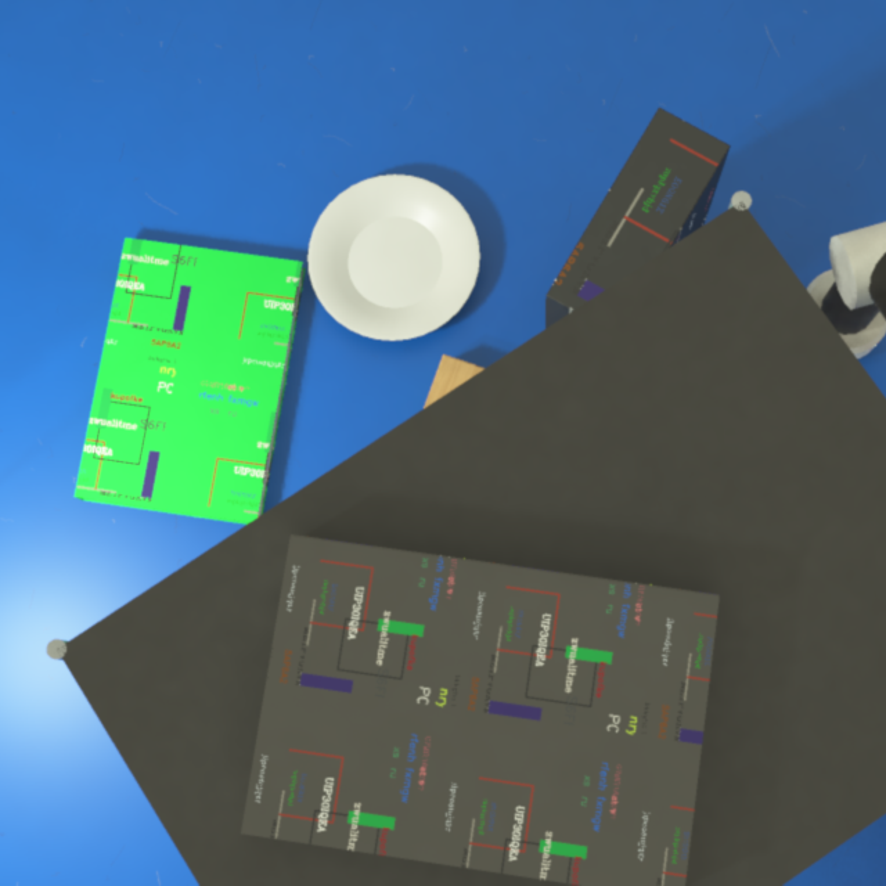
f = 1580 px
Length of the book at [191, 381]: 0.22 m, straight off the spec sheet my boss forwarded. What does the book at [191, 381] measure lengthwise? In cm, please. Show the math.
Actual size = 22.0 cm (given)
No estimate is needed, so the answer is 22.0 cm.
